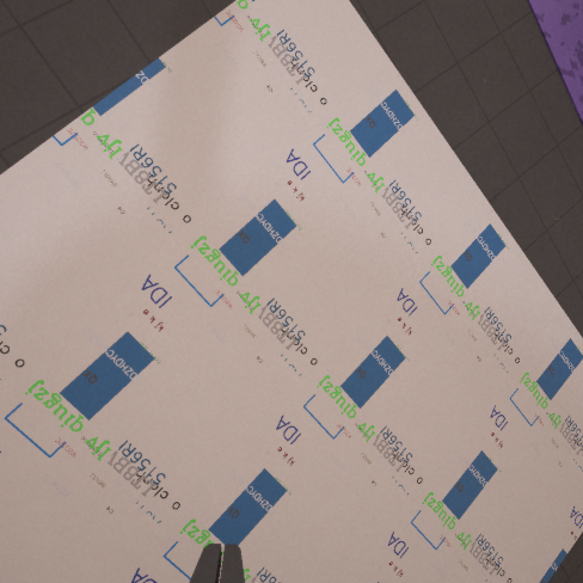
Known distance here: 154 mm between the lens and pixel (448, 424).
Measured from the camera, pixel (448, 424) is 154 mm away.
